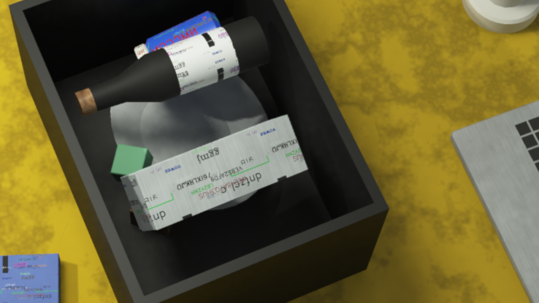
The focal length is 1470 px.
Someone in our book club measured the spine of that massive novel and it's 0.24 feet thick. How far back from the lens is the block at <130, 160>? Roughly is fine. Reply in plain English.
The block at <130, 160> is at a depth of 6 feet.

